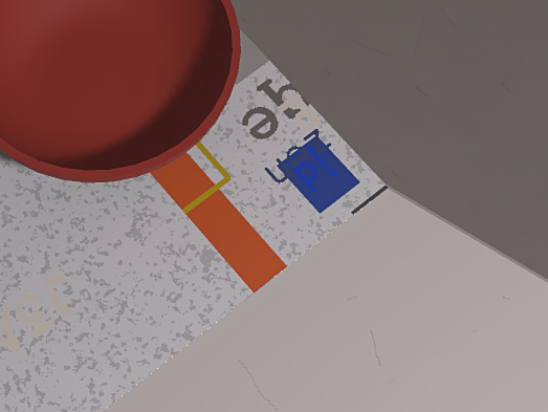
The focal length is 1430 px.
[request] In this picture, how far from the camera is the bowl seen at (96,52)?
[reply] 532 millimeters
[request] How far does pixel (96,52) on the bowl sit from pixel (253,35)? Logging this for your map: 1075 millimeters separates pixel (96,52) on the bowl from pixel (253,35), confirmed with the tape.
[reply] 1075 millimeters
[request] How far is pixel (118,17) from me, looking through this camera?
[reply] 538 millimeters
